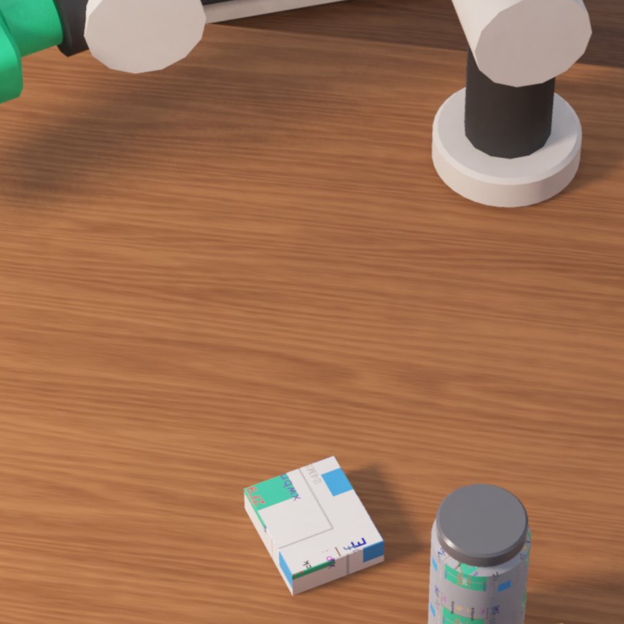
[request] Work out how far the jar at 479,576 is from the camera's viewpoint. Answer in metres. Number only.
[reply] 1.83
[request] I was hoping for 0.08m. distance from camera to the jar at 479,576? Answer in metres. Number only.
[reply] 1.83
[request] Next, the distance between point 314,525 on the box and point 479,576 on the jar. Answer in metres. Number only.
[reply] 0.2
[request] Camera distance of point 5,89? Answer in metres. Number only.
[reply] 2.05
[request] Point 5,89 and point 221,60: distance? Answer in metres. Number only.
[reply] 0.35
